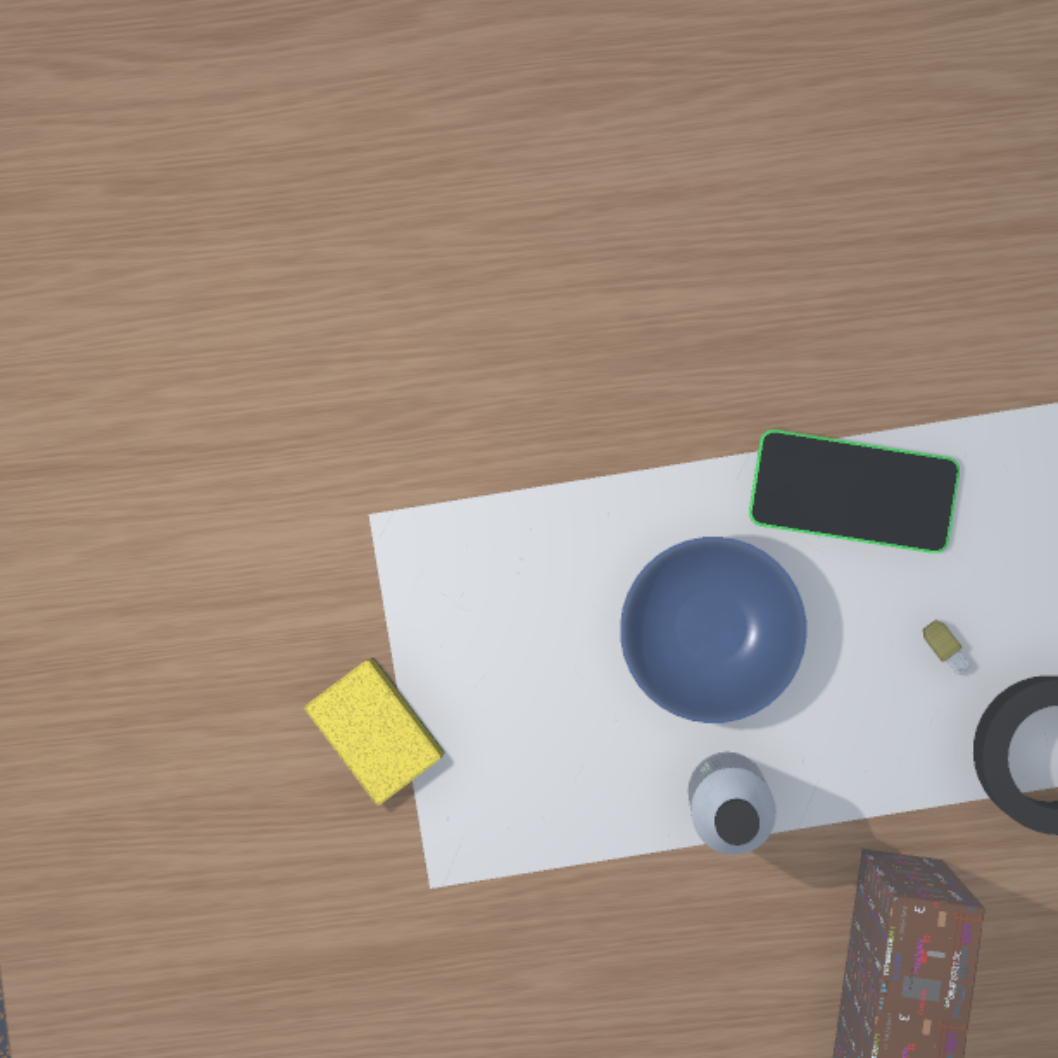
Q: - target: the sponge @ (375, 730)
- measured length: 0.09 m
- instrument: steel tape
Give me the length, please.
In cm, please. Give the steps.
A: True size = 9.0 cm, as given
So the length is 9.0 cm.
